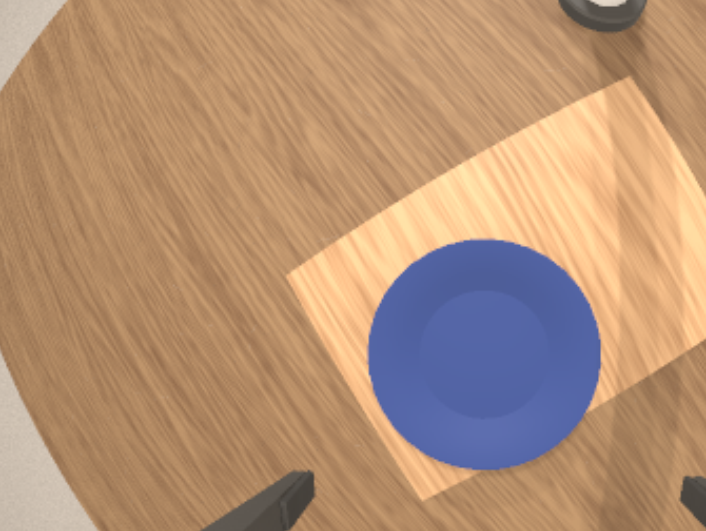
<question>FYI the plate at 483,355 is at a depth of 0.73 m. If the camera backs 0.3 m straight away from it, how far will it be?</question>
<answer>1.03 m</answer>
